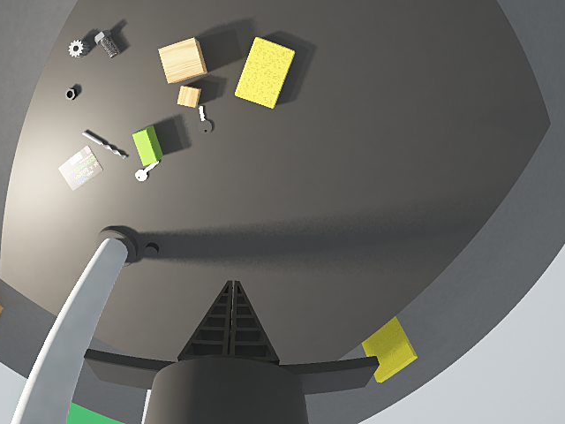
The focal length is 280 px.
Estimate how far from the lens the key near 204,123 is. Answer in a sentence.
The depth at the key near 204,123 is 40.9 cm.
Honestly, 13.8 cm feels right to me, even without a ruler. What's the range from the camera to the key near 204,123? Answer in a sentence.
Measured from the camera, the key near 204,123 is 40.9 cm away.
